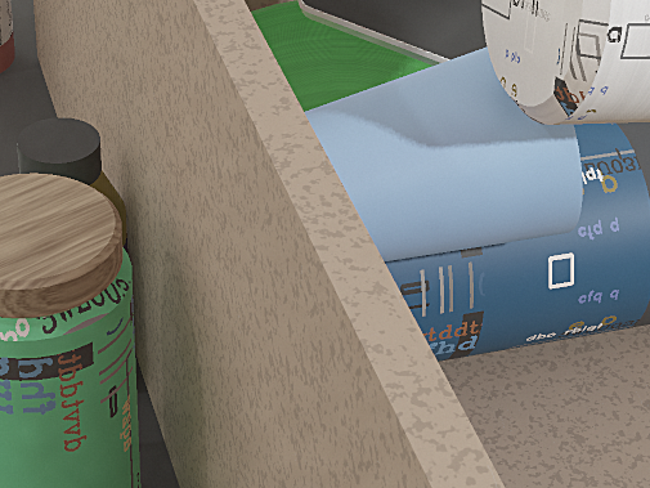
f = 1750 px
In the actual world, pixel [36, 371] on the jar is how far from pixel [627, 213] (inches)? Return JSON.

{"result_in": 9.4}

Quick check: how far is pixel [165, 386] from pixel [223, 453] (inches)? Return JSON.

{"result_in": 3.8}

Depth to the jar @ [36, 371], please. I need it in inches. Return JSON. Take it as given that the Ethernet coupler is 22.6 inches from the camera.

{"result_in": 21.3}

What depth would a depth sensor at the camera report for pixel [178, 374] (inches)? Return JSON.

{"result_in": 23.9}

